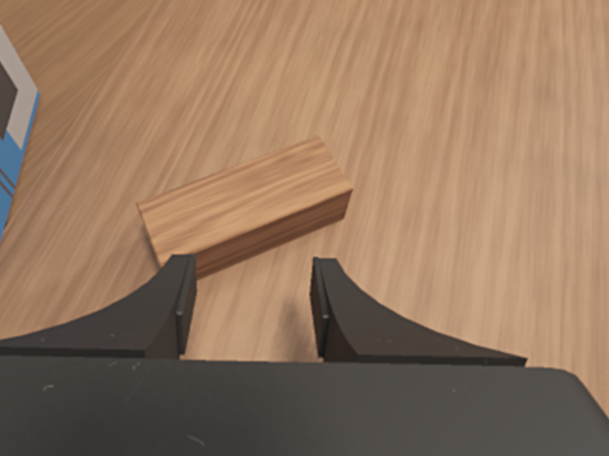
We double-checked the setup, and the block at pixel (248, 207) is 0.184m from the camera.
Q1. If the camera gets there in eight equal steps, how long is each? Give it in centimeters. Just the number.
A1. 2.3

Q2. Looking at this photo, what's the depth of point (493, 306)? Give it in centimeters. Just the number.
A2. 20.1

